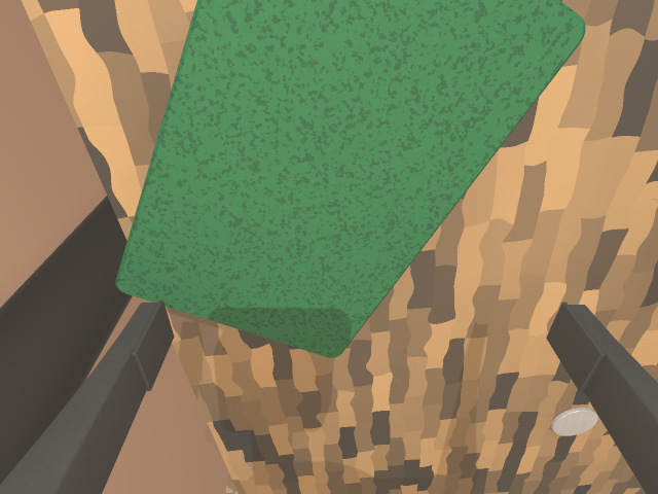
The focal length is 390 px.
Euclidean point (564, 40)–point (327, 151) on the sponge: 2.1 inches
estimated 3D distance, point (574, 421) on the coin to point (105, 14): 10.3 inches
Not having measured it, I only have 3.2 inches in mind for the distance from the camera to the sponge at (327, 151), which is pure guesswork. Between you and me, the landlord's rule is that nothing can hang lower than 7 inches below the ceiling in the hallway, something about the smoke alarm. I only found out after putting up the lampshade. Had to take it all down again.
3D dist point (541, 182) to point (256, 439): 7.1 inches
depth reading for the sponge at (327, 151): 3.5 inches
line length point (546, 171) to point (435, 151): 2.4 inches
